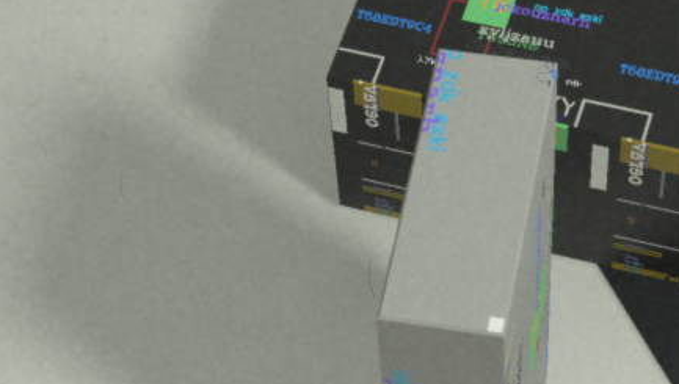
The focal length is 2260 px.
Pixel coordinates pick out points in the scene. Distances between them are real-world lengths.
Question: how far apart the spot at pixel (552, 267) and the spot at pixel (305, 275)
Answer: 8.5 cm

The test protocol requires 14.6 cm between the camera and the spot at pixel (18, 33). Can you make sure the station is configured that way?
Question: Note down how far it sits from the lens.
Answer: 85.4 cm

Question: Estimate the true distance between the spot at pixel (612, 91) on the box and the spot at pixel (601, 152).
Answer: 2 cm

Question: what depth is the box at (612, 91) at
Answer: 72.4 cm

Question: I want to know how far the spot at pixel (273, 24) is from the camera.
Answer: 84.8 cm

